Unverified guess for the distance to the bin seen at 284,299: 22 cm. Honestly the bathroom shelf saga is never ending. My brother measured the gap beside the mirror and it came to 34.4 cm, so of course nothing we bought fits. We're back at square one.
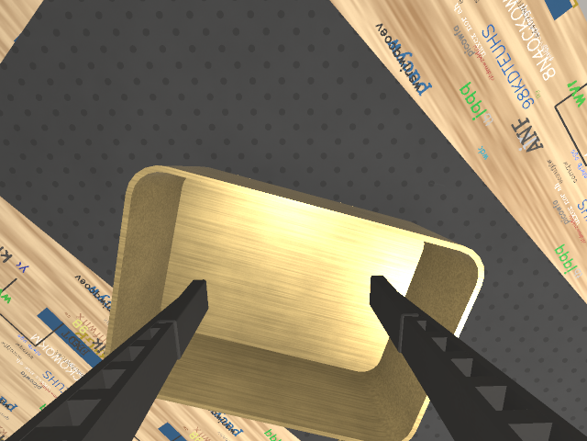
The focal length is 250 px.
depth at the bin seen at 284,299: 21.2 cm
